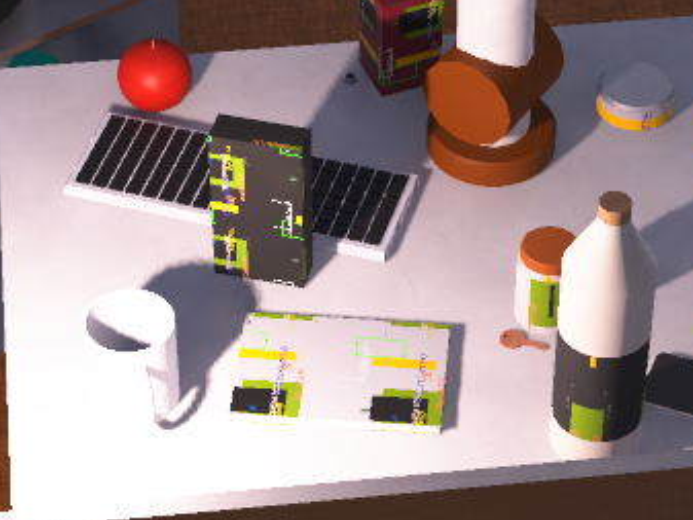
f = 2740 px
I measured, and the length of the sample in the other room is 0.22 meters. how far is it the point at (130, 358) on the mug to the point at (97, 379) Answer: 0.06 meters.
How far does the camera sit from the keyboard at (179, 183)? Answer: 2.92 meters.
